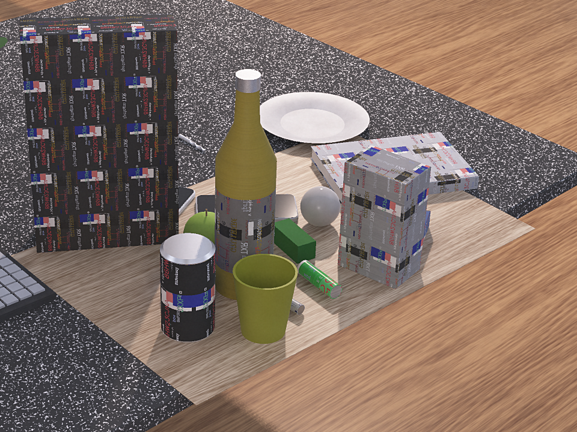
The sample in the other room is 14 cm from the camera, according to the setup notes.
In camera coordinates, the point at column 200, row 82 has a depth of 217 cm.
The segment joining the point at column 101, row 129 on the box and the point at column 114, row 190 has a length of 9 cm.
